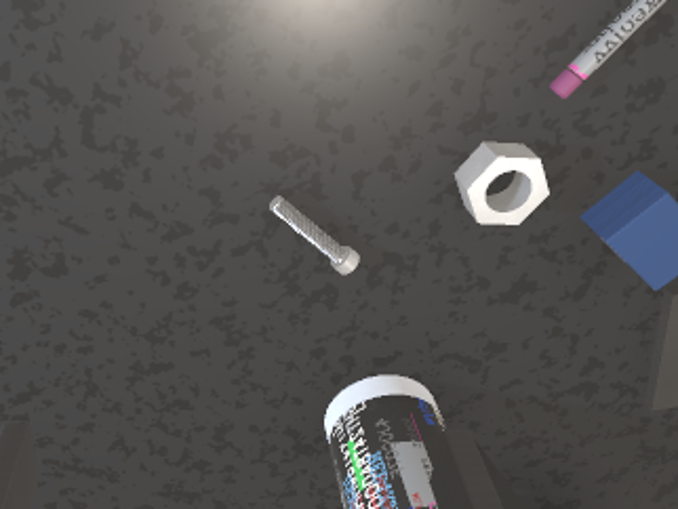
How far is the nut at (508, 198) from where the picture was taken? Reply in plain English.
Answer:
That's 32.6cm.
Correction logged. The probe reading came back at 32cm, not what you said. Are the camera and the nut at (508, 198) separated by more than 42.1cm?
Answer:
No.
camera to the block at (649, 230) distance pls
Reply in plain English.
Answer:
32.2cm.
